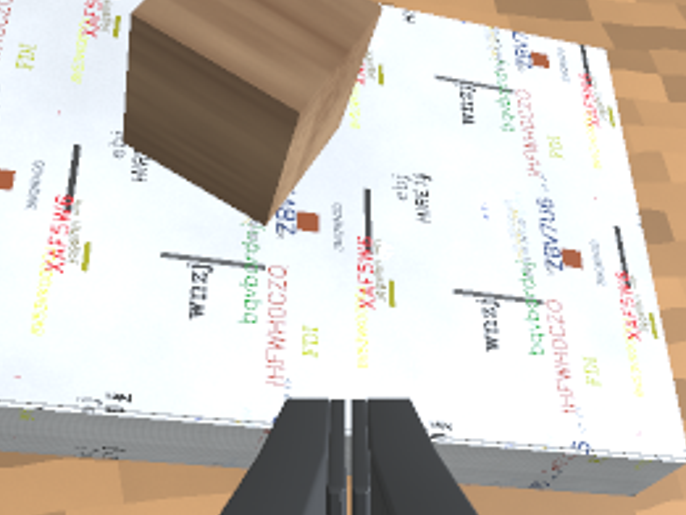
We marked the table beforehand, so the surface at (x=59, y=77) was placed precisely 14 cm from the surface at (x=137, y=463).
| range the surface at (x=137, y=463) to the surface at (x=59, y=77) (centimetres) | 14 |
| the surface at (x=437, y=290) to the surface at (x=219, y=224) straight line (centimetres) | 8 |
